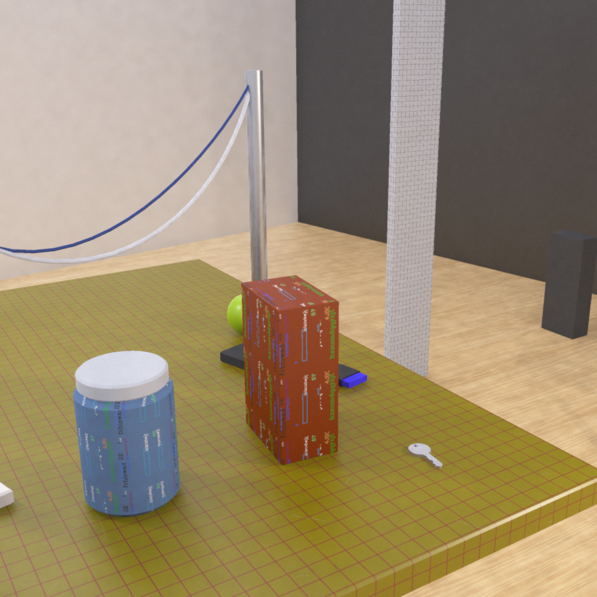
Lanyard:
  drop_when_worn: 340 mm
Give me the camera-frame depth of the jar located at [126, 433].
620 mm

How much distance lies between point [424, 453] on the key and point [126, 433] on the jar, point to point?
295 mm

